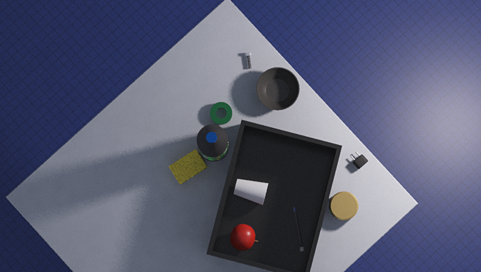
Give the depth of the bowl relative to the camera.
4.92 m
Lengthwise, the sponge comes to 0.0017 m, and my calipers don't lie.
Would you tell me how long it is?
It looks closer to 0.09 m, so I'd double-check that 0.0017 m.
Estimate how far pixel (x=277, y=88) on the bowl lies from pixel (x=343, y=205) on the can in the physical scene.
0.4 m
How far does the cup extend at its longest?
0.09 m
